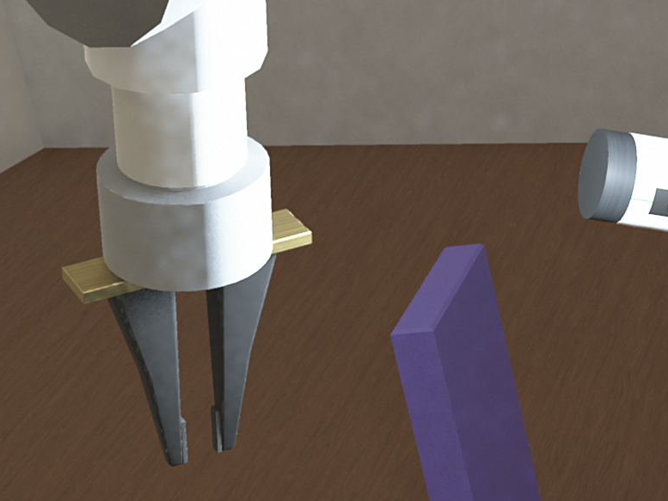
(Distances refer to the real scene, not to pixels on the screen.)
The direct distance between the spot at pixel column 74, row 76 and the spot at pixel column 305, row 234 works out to 401.1 centimetres.
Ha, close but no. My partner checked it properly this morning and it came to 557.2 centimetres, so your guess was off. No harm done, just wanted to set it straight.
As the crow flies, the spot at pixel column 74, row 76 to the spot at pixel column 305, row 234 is 557.2 centimetres.
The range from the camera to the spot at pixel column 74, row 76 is 685.1 centimetres.
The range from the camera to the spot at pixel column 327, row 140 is 640 centimetres.
